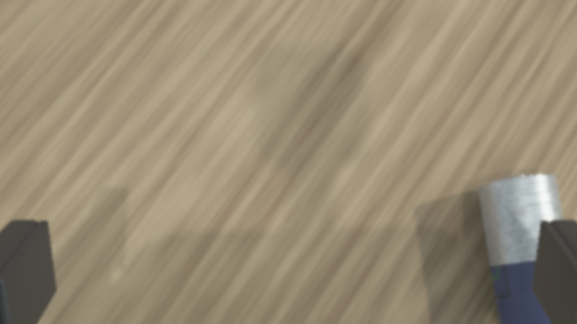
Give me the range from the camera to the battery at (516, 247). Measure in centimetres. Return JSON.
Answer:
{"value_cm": 24}
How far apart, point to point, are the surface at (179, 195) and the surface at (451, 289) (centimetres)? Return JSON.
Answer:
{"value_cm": 10}
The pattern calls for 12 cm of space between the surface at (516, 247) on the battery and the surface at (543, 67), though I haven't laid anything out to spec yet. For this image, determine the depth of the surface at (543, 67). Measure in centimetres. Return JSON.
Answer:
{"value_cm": 28}
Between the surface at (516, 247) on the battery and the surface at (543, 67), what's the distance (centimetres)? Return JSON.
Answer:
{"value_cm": 8}
